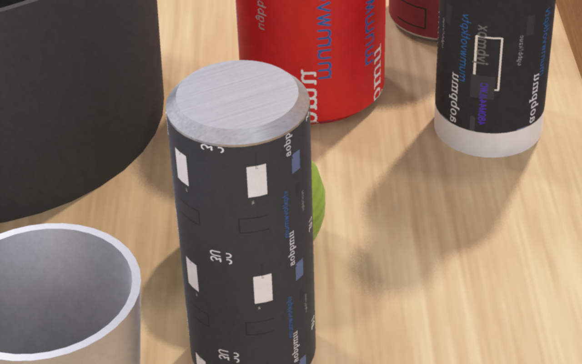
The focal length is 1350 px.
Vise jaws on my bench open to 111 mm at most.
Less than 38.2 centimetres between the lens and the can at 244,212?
No

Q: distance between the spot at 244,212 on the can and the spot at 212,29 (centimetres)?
They're about 31.1 centimetres apart.

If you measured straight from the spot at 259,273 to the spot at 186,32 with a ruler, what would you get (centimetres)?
30.3 centimetres

